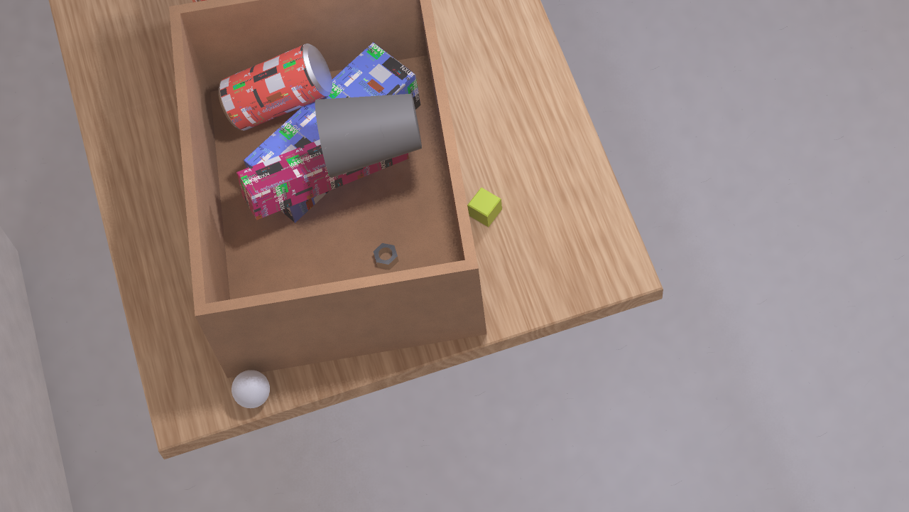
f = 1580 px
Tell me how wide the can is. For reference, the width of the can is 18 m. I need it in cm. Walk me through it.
18 m can't be right, so I'll go by the picture.
Depth ~ 184.9 cm
Edges: (264, 62), (286, 113)
Apparent span = sqrt((286 - 264)**2 + (113 - 62)**2) = 56 px
Actual span = depth * apparent span / focal length = 184.9 * 56 / 1580 = 6.6 cm
